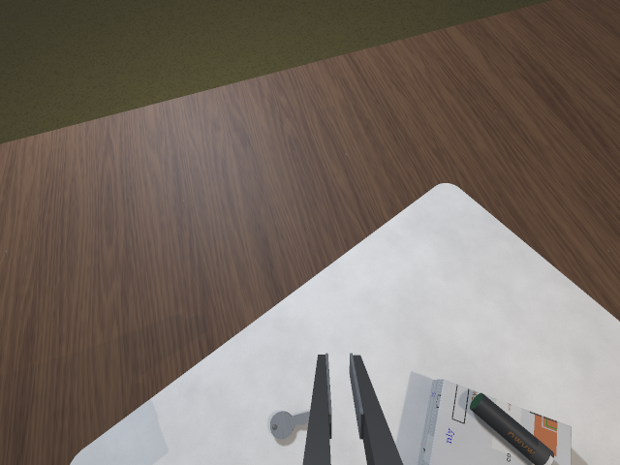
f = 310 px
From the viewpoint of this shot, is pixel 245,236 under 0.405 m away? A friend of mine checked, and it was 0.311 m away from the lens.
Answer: Yes.
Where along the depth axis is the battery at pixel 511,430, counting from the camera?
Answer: Approx. 0.194 m.
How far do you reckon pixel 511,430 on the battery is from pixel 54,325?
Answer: Approx. 0.372 m.
